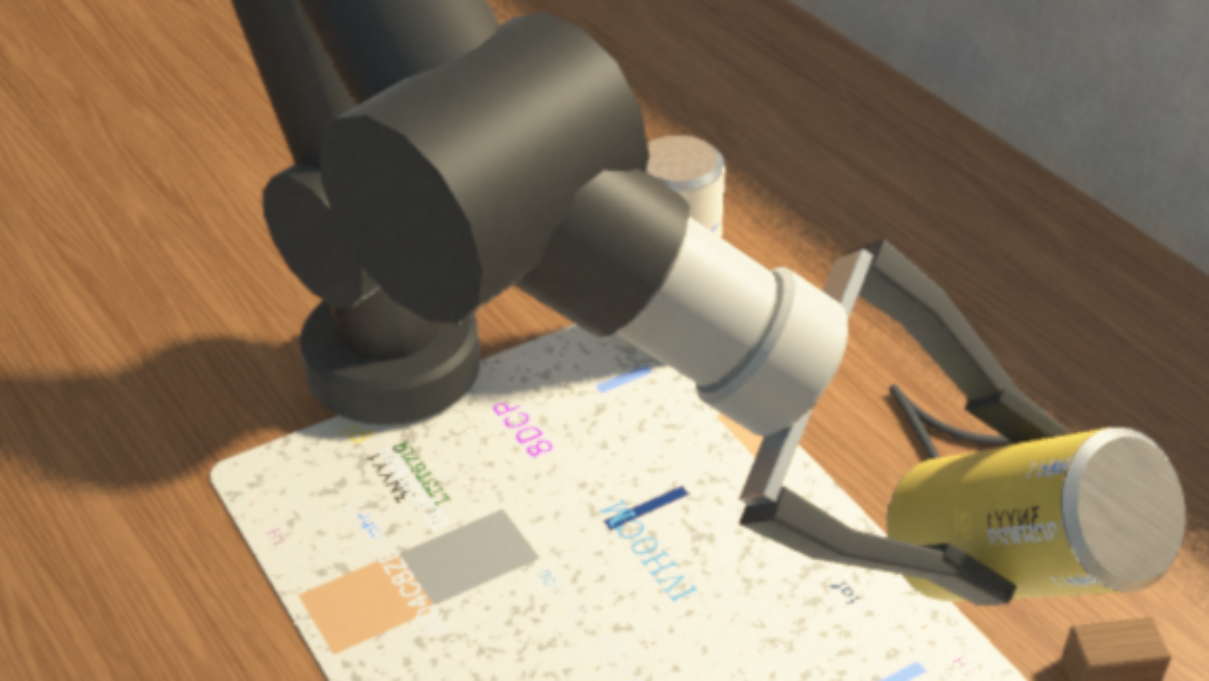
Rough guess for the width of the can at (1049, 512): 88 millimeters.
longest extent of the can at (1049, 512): 130 millimeters
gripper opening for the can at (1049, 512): 63 millimeters
